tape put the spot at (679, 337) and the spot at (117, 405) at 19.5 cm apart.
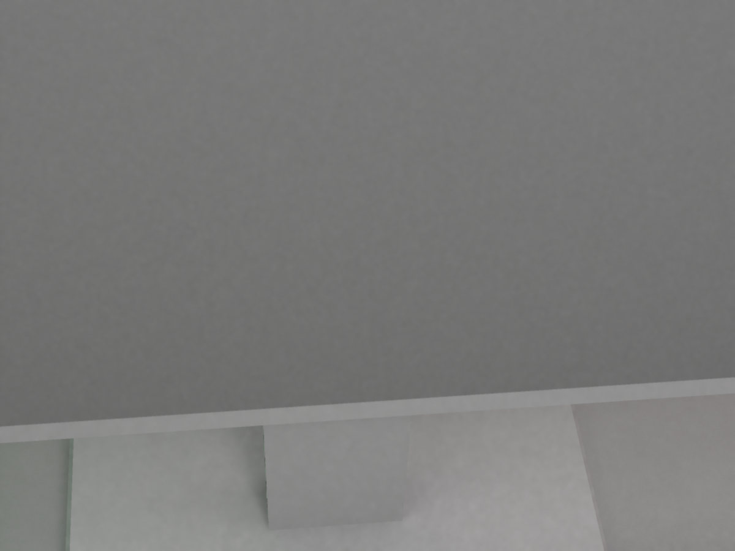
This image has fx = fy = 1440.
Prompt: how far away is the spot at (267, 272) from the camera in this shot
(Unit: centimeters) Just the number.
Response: 44.9

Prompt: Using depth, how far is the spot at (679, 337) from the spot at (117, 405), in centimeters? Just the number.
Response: 19.5

